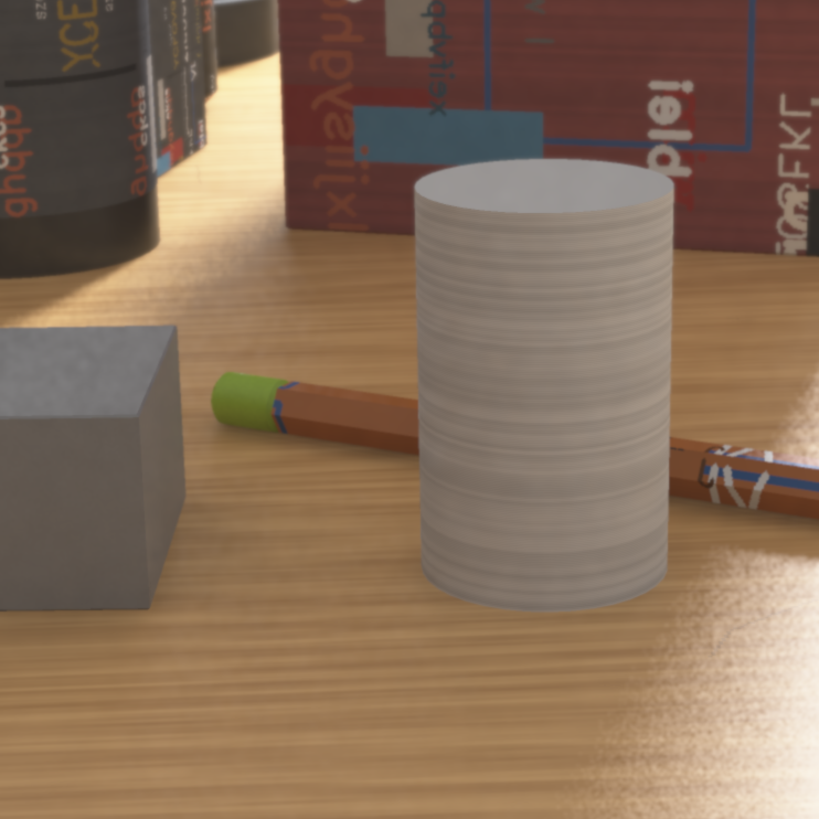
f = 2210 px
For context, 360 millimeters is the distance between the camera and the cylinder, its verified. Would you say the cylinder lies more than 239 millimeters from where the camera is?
yes
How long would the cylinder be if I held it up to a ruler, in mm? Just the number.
79
